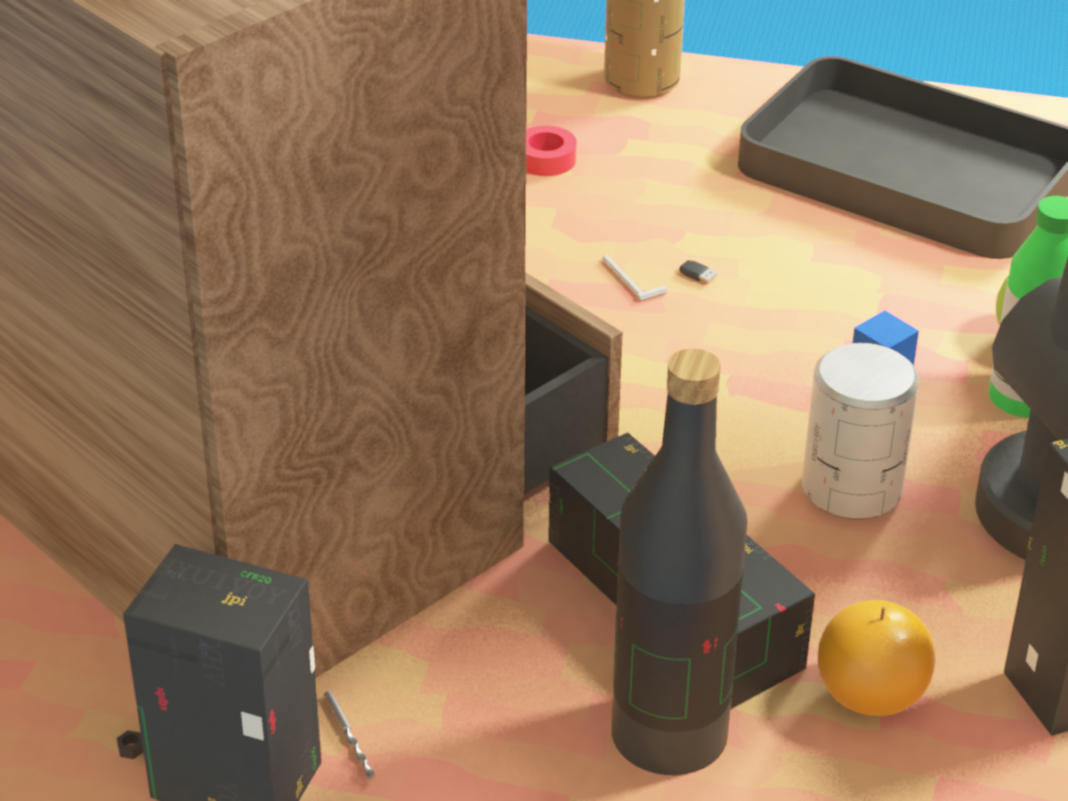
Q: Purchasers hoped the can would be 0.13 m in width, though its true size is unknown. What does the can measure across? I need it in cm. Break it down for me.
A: Depth ≈ 157.1 cm
Edge pixels: (808, 424), (910, 438)
Size in the image = √((910 − 808)² + (438 − 424)²) = 103 px
Focal length ≈ 2220 px
True size = depth × size in the image ÷ focal length = 157.1 × 103 ÷ 2220 = 7.3 cm
